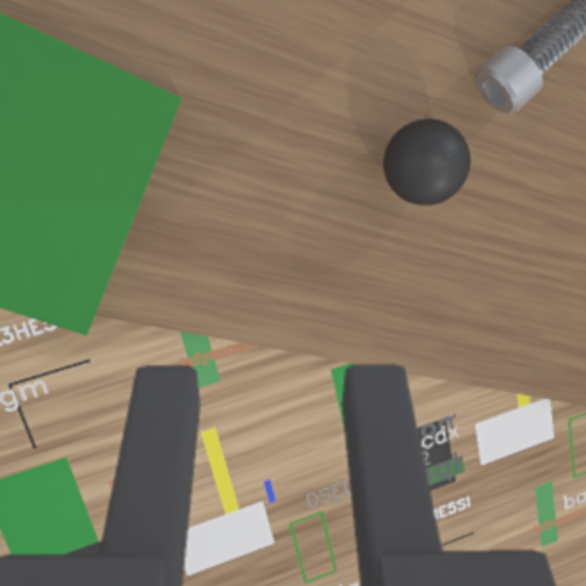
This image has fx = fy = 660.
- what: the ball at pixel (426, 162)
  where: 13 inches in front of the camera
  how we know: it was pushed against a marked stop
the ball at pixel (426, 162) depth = 13 inches
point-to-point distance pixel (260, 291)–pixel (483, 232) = 5.5 inches
